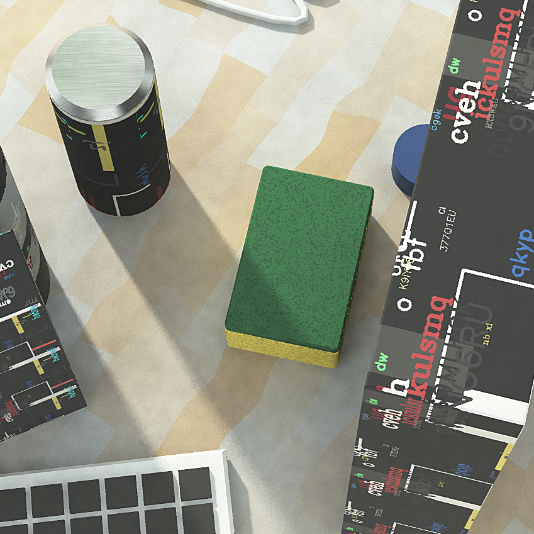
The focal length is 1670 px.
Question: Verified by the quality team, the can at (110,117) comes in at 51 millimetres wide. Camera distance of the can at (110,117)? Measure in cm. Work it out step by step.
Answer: True size = 5.1 cm, as given
Edges: (62, 134), (160, 104)
Size in pixels = √((160 − 62)² + (134 − 104)²) = 102 px
Distance = focal length × true size ÷ size in pixels = 1670 × 5.1 ÷ 102 = 83.5 cm
